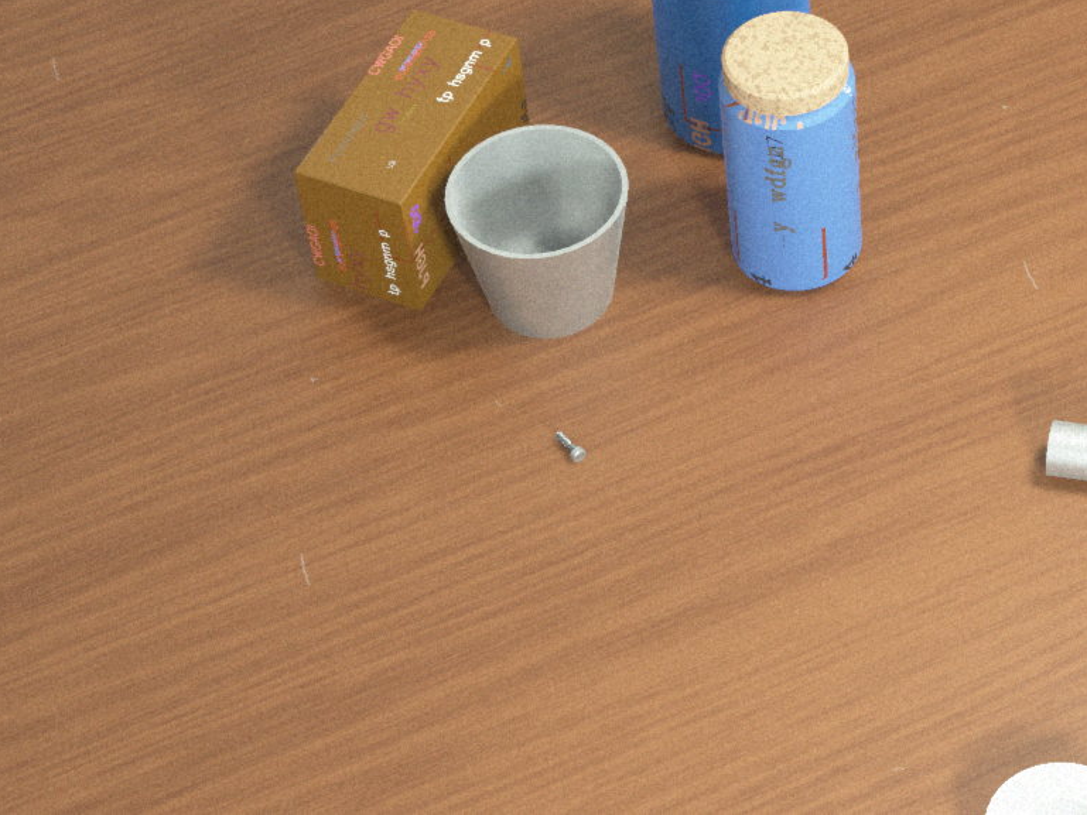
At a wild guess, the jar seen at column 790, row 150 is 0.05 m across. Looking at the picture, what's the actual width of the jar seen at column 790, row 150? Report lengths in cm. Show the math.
Depth ≈ 161.4 cm
Edge pixels: (724, 155), (856, 146)
Size in pixels = √((856 - 724)² + (155 - 146)²) = 132 px
Focal length ≈ 3300 px
Physical size = depth × size in pixels / focal length = 161.4 × 132 / 3300 = 6.5 cm
